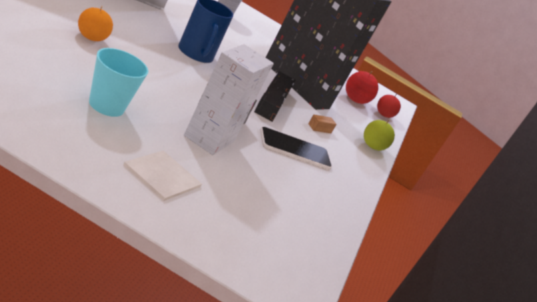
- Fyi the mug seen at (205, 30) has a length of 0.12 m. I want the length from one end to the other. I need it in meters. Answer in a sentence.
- The stated value is 0.12 m.
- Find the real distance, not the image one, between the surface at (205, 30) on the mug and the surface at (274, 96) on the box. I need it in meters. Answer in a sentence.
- I get 0.17 m.
